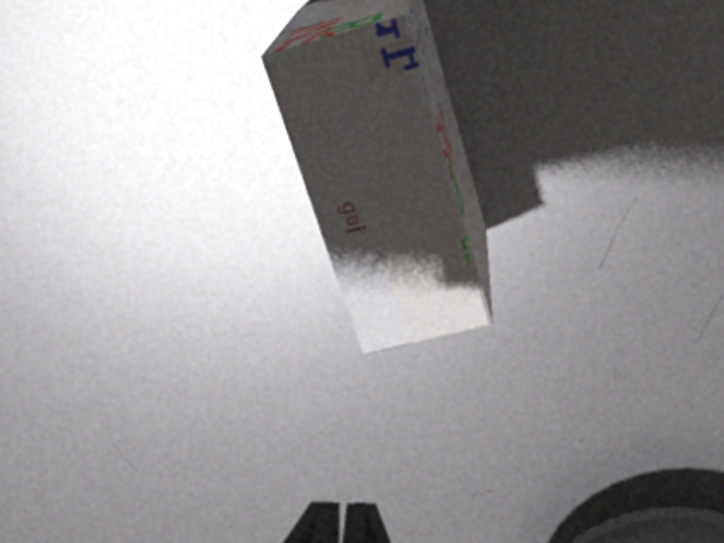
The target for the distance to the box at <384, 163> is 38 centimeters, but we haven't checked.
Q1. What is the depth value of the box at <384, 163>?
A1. 21 centimeters

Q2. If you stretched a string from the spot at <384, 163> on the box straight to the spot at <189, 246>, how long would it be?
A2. 9 centimeters

